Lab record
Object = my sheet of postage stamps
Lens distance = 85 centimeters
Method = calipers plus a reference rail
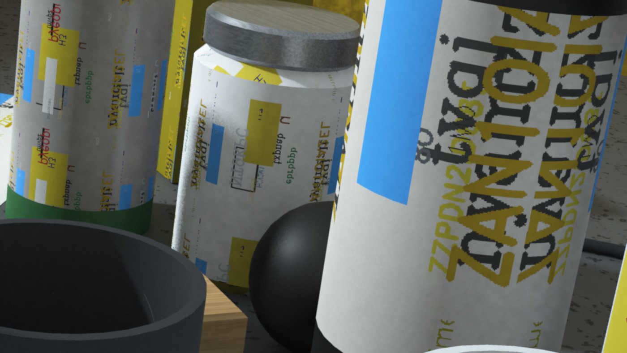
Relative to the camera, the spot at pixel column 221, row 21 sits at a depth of 49.4 centimeters.
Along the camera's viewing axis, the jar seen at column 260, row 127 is 49.3 centimeters out.
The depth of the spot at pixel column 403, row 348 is 37.5 centimeters.
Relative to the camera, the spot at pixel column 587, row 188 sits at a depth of 37.5 centimeters.
